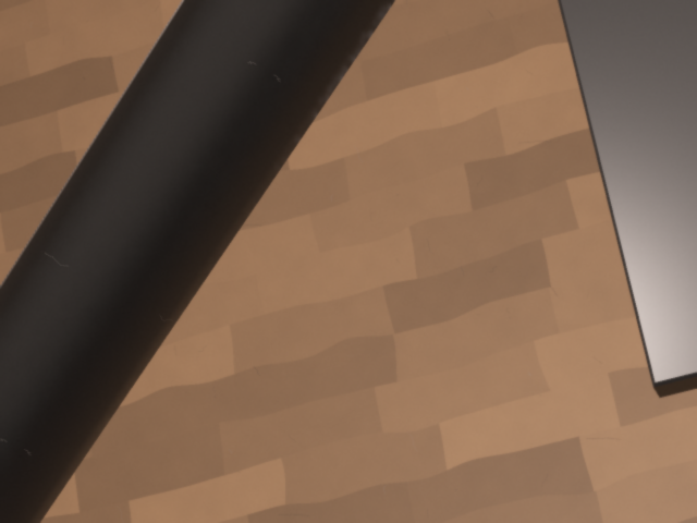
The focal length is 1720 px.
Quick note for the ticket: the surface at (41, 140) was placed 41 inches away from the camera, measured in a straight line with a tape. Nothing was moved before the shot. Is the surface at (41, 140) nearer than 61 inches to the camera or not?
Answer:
Yes.
